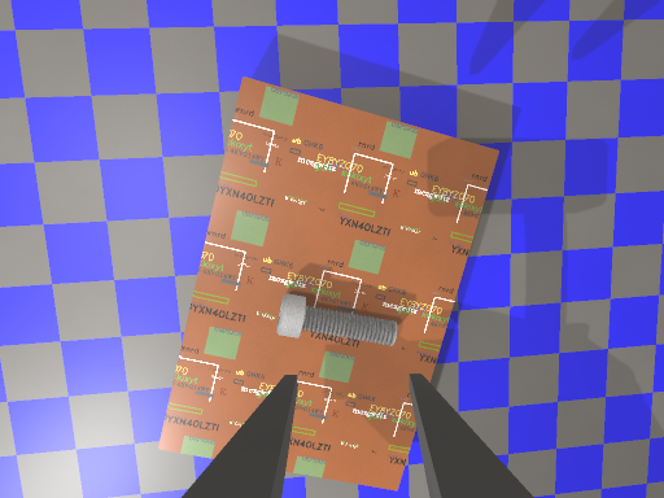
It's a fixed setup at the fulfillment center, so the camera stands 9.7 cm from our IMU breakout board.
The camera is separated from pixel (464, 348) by 24.7 cm.
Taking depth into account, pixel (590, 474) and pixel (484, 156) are 20.1 cm apart.
